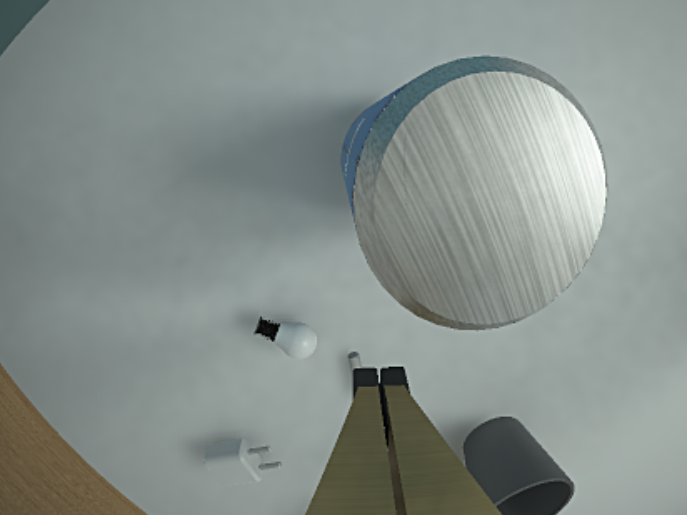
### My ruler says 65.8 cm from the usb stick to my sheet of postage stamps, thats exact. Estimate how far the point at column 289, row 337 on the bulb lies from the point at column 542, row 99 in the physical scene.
17.3 cm

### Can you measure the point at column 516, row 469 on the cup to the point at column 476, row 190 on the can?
21.2 cm

